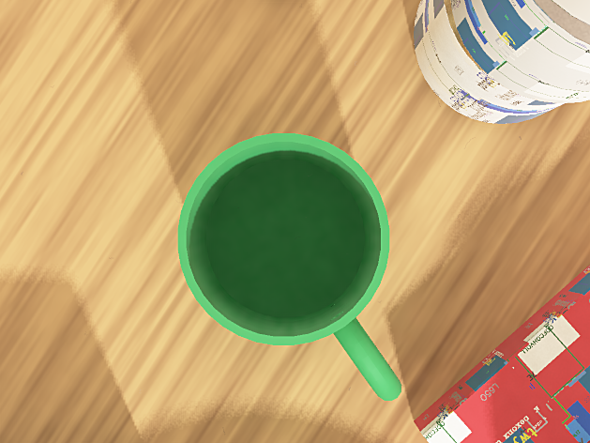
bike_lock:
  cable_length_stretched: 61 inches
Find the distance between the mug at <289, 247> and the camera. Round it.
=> Roughly 20 inches from the viewpoint.
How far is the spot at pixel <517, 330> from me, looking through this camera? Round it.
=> 20 inches.
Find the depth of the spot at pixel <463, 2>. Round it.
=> 15 inches.
